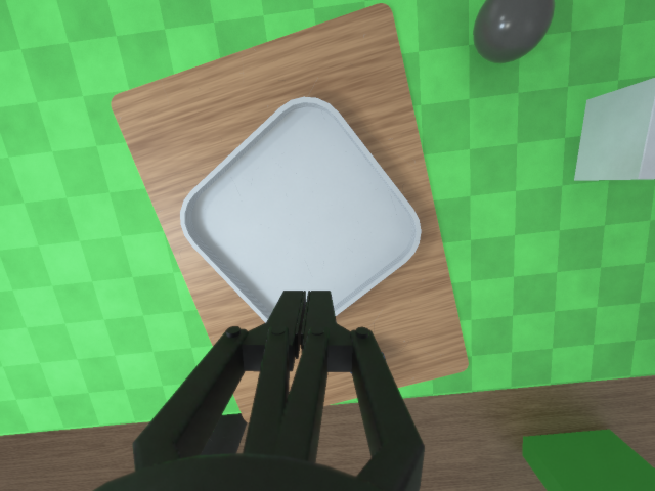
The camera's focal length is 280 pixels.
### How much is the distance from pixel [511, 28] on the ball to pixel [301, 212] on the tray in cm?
25.9 centimetres

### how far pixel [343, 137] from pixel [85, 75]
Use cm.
29.2 centimetres

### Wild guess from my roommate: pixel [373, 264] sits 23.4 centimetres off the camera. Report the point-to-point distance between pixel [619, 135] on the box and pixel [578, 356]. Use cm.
28 centimetres

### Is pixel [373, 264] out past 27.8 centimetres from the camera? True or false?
true

